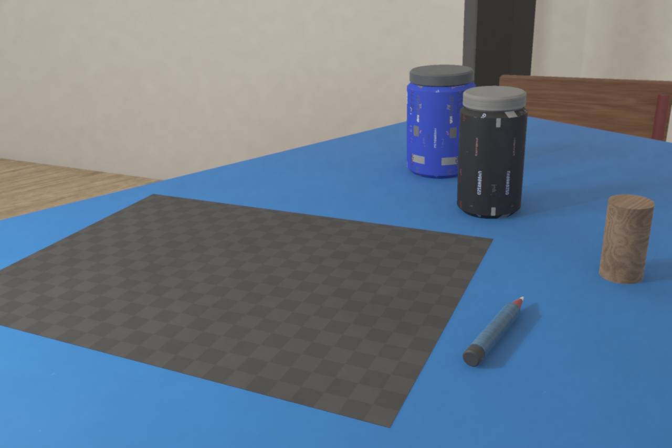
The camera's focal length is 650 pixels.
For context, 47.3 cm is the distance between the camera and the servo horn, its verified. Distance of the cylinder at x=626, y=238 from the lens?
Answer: Close to 52.6 cm.
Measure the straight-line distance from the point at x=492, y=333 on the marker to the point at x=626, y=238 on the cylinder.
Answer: Roughly 15.7 cm in a straight line.
